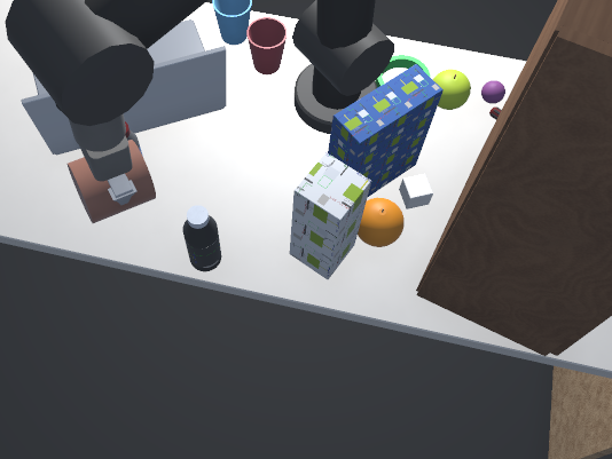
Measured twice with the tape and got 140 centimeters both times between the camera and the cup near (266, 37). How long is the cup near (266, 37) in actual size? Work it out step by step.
Distance from the camera = 140.0 cm (your figure)
Endpoints: (267, 17), (267, 73)
Size in pixels = 73 − 17 = 56 px
Focal length ≈ 710 px
Actual size = distance from the camera × size in pixels / focal length = 140.0 × 56 / 710 = 11.0 cm
